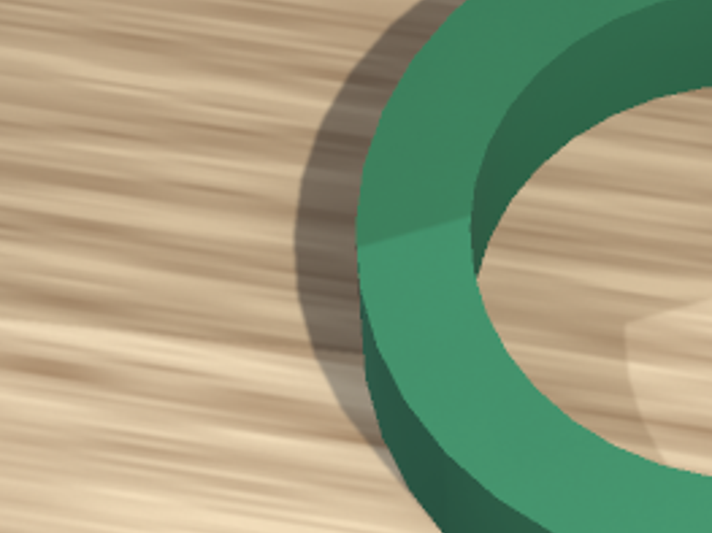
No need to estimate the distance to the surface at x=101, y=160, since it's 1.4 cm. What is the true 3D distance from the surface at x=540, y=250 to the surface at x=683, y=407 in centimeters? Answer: about 3.1 cm
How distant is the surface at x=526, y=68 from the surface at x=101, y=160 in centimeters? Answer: about 6.3 cm
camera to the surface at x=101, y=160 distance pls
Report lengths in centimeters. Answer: It looks closer to 80.3 cm, so I'd double-check that 1.4 cm.
